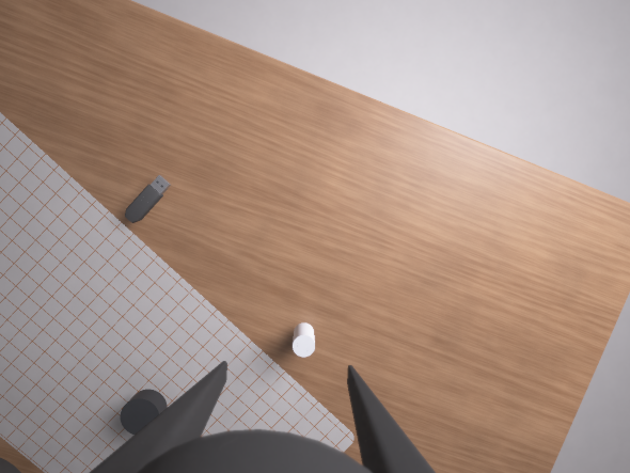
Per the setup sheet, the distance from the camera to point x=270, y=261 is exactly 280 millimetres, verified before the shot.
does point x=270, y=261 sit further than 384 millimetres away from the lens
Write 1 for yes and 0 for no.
0
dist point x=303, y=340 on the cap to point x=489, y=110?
I get 1279 millimetres.
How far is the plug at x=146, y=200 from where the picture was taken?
Depth: 266 millimetres.
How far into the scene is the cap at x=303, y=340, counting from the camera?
The depth is 253 millimetres.
